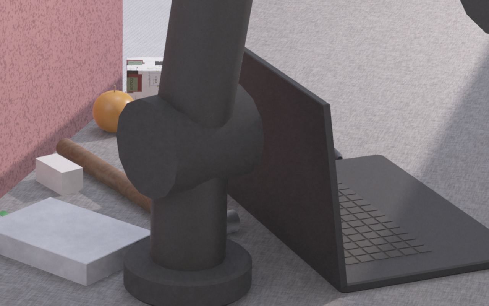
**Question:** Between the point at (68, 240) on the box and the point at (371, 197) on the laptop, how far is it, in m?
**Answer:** Around 0.41 metres, point to point.

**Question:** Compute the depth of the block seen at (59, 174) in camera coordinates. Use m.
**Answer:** I'd estimate 2.12 metres.

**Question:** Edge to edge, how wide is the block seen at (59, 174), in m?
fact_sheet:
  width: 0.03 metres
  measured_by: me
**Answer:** 0.03 metres wide.

